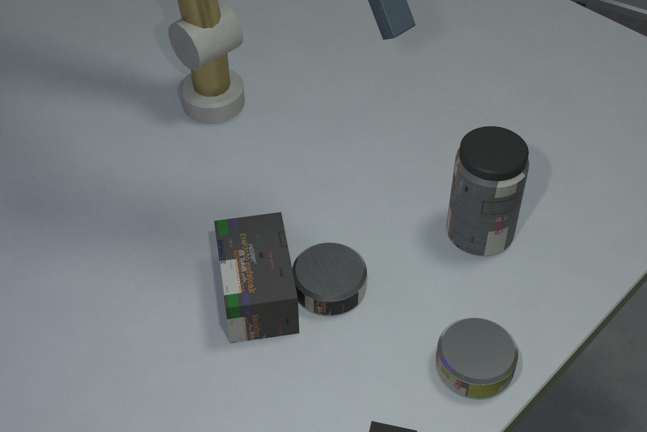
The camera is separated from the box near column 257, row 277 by 41.2 in.
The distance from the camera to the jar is 41.8 in.
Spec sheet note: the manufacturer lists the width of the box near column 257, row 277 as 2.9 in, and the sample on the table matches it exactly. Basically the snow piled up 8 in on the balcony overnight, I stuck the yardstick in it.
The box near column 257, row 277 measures 2.9 in across.
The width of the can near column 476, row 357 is 3.1 in.
